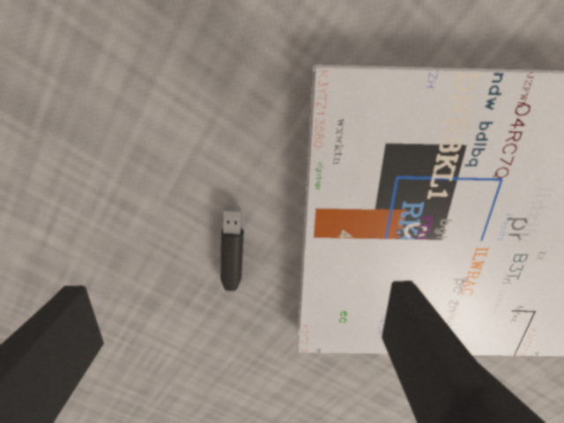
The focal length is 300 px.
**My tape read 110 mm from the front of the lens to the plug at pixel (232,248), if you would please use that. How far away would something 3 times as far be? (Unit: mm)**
330

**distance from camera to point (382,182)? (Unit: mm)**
97

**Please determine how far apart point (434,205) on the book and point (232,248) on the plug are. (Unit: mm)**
72

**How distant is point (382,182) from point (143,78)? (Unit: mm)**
83

